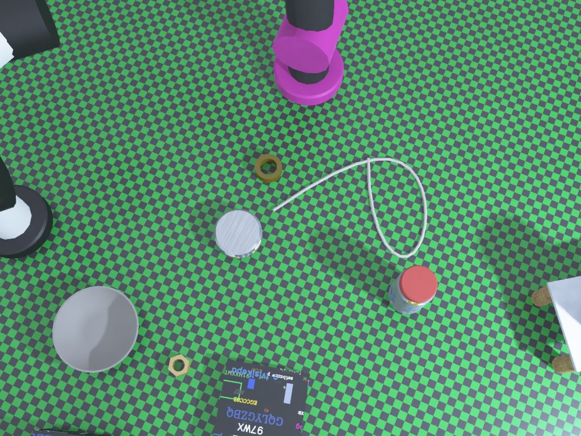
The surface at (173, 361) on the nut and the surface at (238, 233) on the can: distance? Roughly 9.6 inches.
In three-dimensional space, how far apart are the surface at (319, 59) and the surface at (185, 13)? Roughly 14.6 inches.
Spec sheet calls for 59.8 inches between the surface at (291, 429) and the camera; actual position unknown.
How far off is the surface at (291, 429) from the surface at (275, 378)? Roughly 3.3 inches.
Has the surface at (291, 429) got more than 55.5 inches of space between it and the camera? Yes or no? No.
